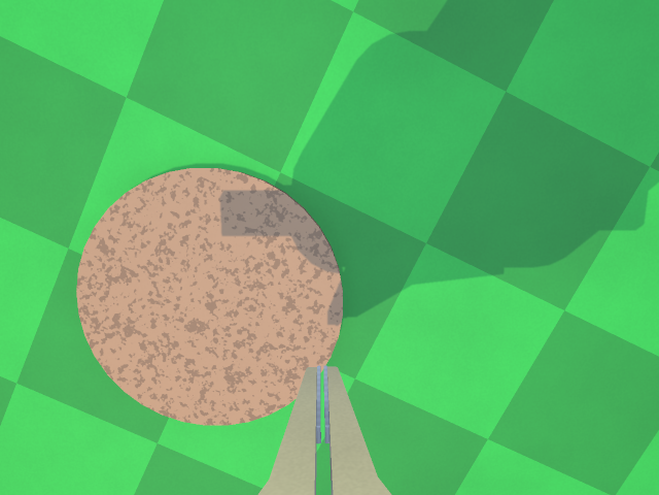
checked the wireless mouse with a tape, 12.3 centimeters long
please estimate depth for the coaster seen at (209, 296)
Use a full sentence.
The z-distance from the camera to the coaster seen at (209, 296) is 13.4 centimeters.
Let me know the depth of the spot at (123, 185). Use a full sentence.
The distance from the camera to the spot at (123, 185) is 13.2 centimeters.
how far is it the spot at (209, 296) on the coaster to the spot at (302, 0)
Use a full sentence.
The direct distance between the spot at (209, 296) on the coaster and the spot at (302, 0) works out to 9.8 centimeters.
